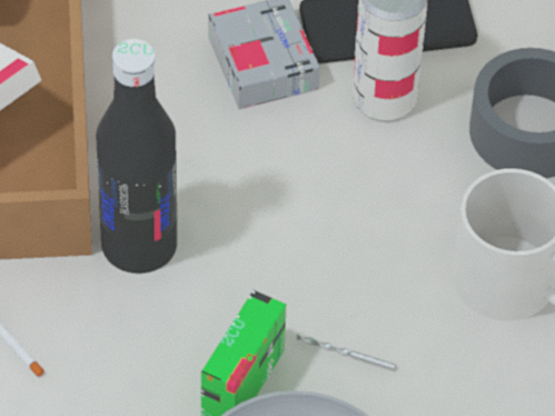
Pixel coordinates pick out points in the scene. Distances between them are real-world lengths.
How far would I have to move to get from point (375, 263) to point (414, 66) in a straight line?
Approximately 0.16 m.

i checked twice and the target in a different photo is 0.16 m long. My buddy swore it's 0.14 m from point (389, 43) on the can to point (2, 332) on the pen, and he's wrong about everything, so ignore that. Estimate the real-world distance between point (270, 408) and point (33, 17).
Approximately 0.45 m.

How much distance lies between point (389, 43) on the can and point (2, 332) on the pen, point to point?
Approximately 0.38 m.

